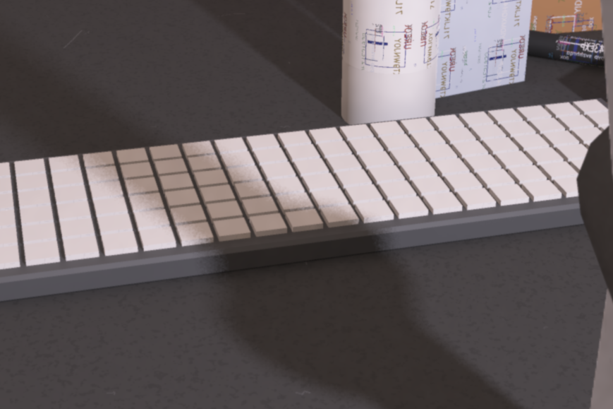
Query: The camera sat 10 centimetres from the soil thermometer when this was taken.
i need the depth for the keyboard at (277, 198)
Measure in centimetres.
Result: 64.5 cm
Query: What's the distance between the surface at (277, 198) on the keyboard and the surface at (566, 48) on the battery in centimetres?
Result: 30.6 cm
